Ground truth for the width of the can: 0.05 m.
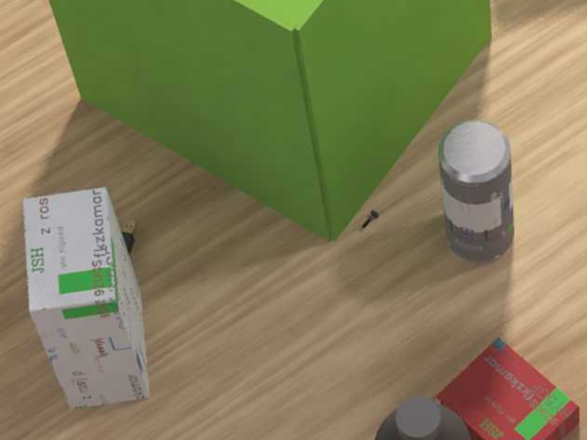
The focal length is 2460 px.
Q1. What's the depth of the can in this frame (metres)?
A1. 1.74 m

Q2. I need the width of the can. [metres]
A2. 0.05 m

